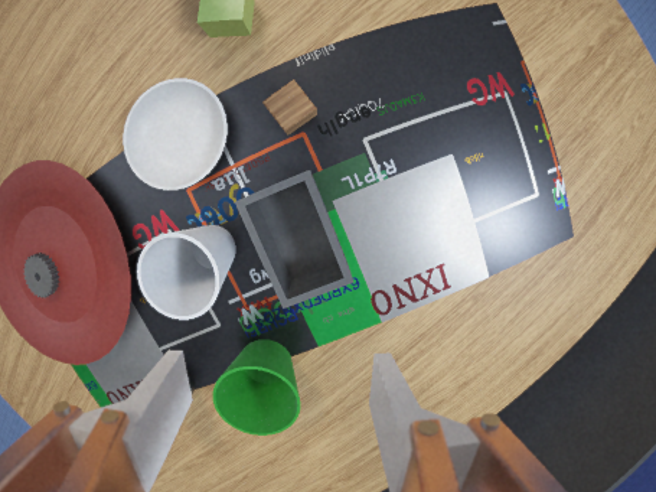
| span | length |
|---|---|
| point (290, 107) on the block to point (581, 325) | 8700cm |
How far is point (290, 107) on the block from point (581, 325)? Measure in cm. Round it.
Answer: It looks closer to 44cm, so I'd double-check that 8700cm.
